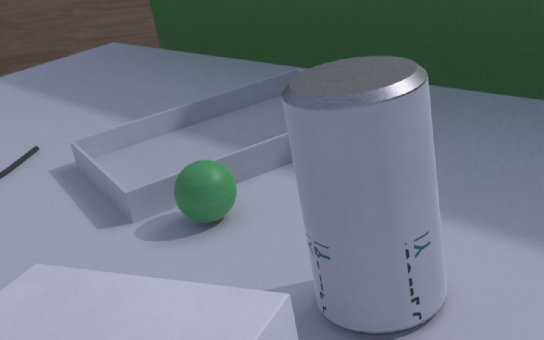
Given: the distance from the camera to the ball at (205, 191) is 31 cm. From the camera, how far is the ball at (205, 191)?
31 cm

